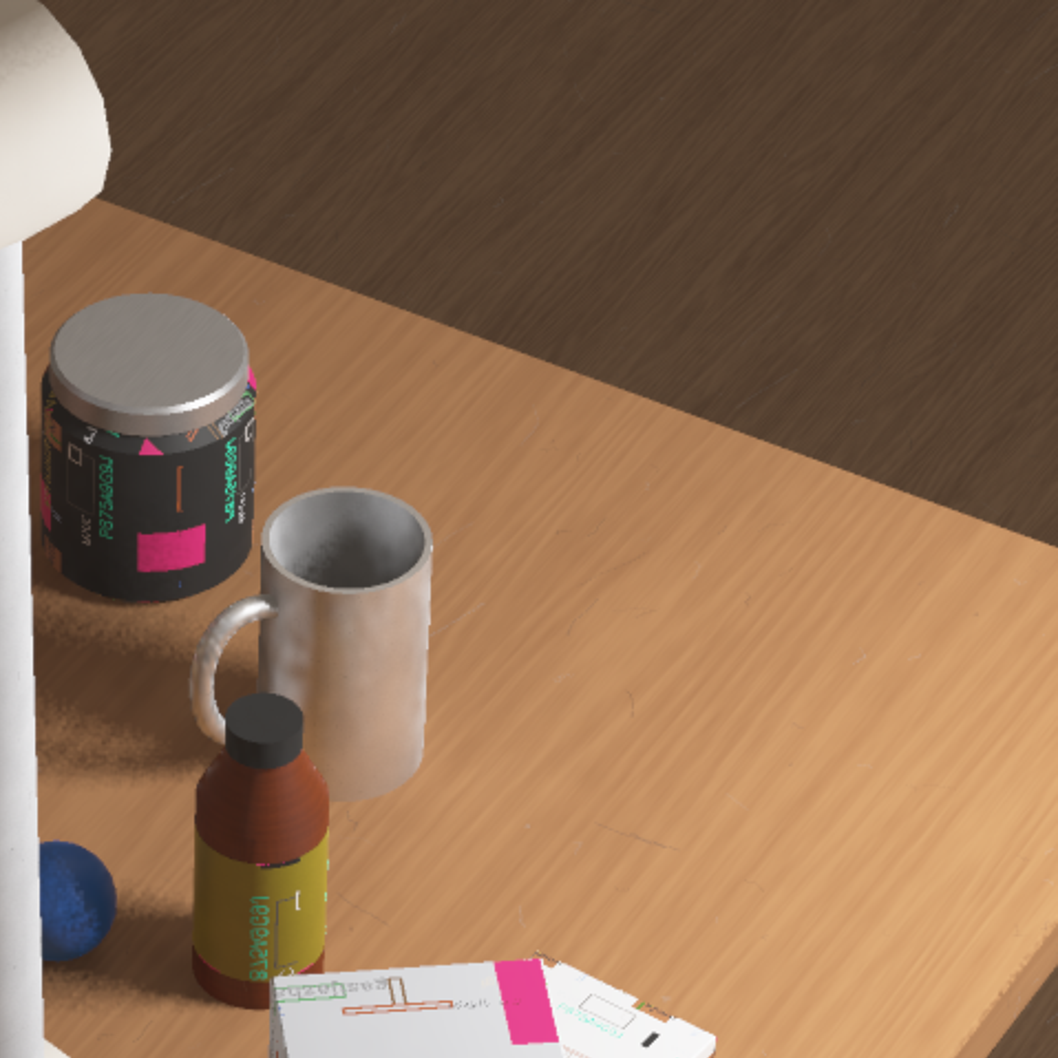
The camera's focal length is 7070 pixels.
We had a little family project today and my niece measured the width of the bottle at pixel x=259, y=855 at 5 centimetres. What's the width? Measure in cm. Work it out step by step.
Physical span ≈ 5.0 cm (your figure)
No estimate is needed, so the answer is 5.0 cm.
